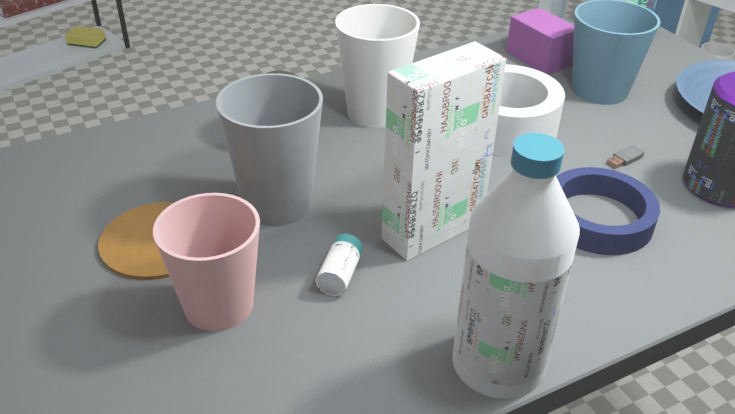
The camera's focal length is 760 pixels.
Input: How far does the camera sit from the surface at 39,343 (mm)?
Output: 579
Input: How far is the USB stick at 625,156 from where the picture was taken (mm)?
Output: 776
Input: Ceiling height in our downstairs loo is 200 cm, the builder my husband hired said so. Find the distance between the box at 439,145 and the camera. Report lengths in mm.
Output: 601
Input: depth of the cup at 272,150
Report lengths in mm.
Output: 627
